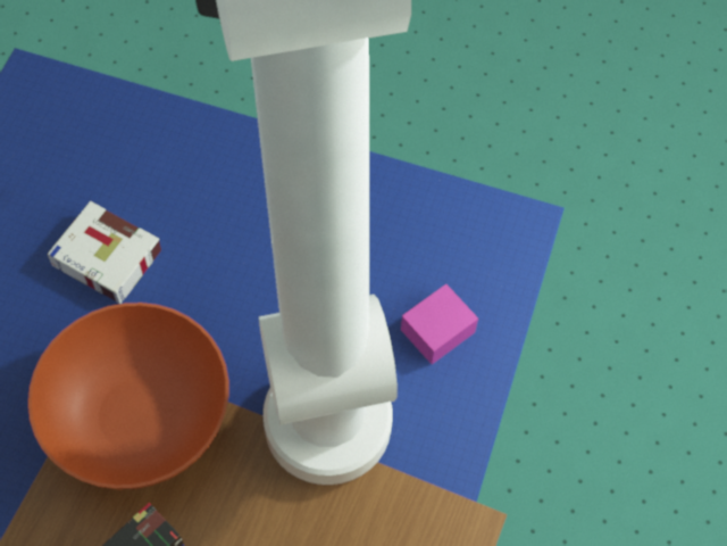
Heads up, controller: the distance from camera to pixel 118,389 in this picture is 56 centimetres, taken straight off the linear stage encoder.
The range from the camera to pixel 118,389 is 56 centimetres.
